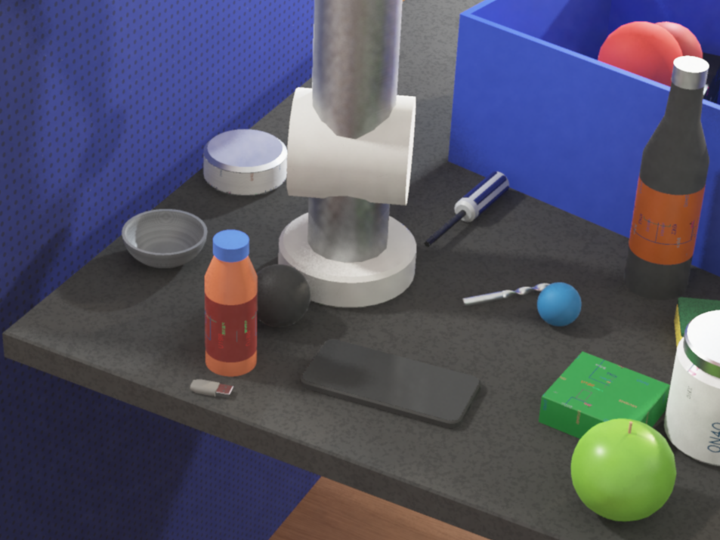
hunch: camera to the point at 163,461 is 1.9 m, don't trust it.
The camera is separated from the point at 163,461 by 2.11 m.
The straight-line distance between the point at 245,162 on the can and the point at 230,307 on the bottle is 0.31 m.
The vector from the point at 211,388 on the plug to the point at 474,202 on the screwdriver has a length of 0.38 m.
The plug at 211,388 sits 1.47 m from the camera.
